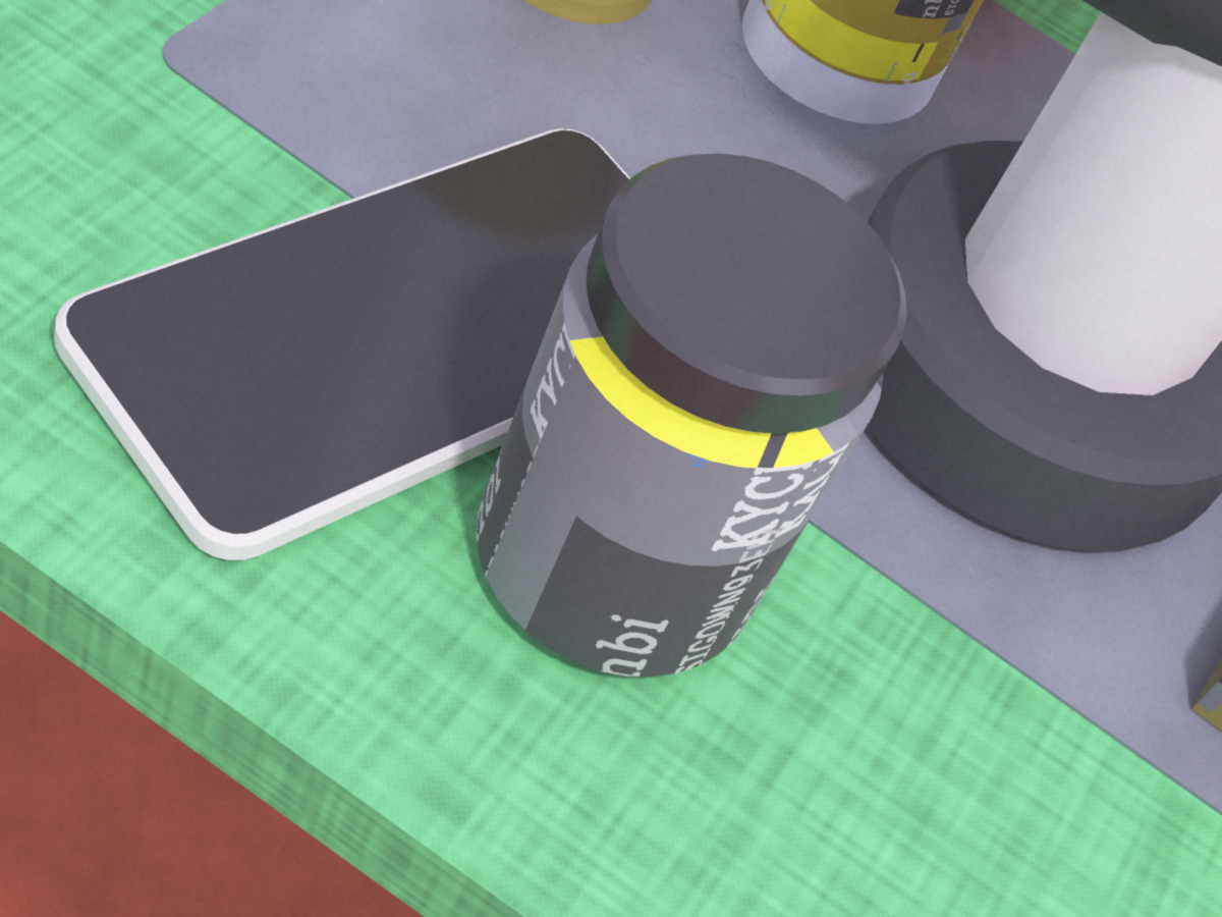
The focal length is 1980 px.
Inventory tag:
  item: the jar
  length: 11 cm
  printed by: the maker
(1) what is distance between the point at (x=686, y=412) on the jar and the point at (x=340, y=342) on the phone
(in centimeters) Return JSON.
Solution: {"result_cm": 11.5}
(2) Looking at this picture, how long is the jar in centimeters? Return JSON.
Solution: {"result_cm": 11}
